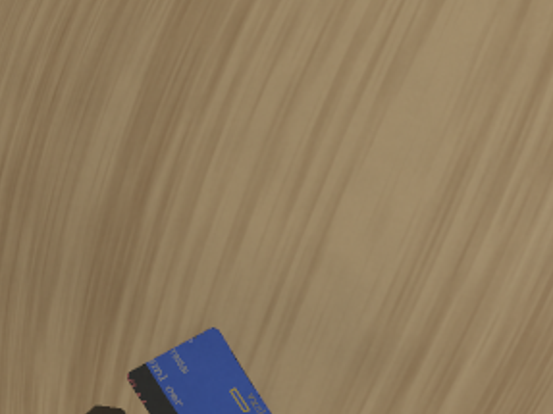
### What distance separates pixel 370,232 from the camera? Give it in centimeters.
16.2

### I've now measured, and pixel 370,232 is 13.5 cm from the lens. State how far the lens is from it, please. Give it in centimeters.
13.5

